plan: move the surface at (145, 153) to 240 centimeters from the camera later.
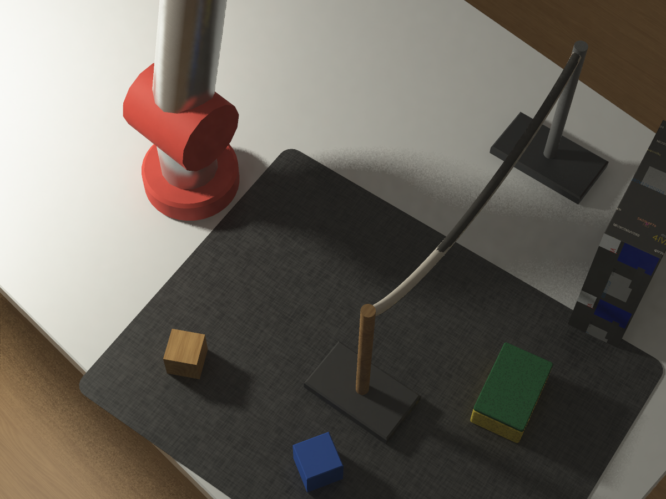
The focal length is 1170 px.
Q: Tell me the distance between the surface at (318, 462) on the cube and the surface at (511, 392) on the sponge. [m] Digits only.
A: 0.219
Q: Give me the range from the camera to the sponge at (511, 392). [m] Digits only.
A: 1.24
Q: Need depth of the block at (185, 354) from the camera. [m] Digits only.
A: 1.261
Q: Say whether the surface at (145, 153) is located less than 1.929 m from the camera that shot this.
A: yes
